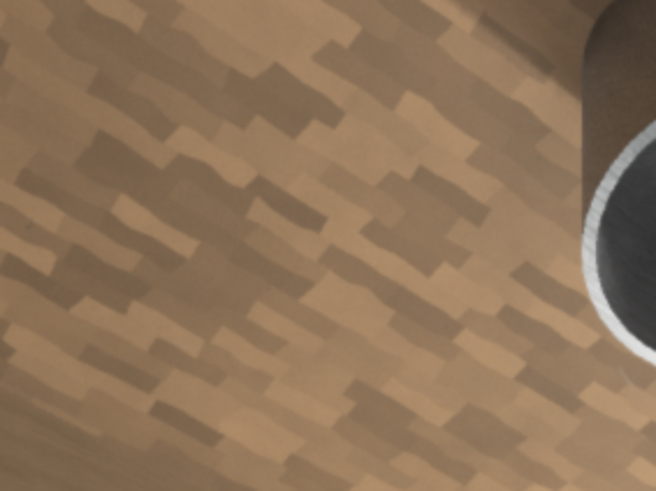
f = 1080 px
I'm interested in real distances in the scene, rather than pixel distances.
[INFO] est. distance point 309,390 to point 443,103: 12.2 cm
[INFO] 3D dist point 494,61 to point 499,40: 0.7 cm
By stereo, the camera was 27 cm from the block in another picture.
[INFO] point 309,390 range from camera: 39.3 cm
